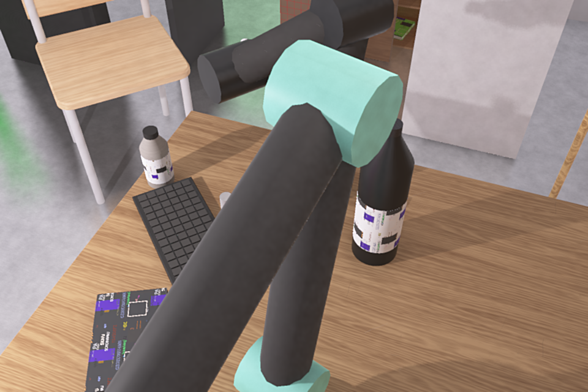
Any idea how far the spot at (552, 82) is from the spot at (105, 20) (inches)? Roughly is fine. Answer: 78 inches
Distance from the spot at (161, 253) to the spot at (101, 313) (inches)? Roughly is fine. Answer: 6 inches
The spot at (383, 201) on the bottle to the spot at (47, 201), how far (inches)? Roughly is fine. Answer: 63 inches
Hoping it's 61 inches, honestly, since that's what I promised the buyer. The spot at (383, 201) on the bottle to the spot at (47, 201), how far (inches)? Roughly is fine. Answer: 63 inches
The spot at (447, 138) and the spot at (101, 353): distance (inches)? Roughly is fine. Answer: 70 inches
